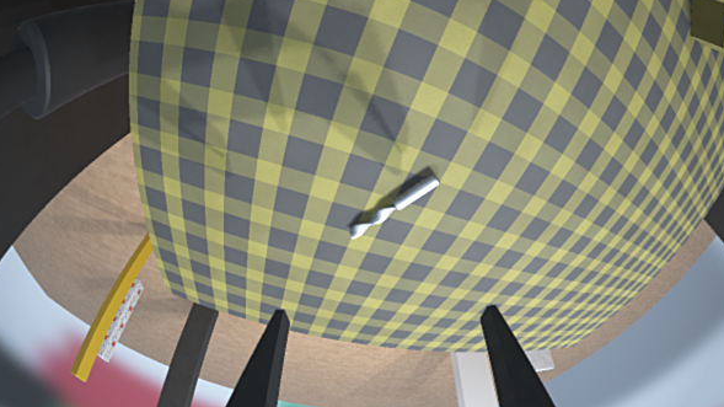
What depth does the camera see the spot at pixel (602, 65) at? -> The depth is 11.5 centimeters.
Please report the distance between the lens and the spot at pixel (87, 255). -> Depth: 143.5 centimeters.
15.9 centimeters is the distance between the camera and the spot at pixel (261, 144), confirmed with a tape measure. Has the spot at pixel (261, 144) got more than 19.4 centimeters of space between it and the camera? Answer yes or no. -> no
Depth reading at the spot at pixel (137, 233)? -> Depth: 123 centimeters.
